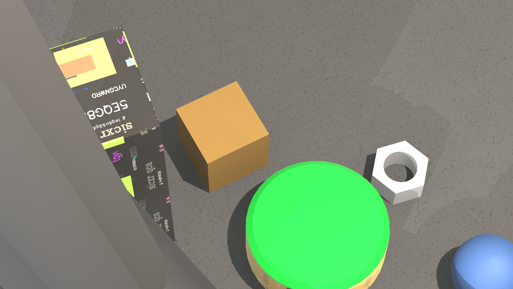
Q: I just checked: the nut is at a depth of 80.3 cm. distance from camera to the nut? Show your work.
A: Depth ~ 80.3 cm (your figure)
There's nothing to calculate: the depth is 80.3 cm.
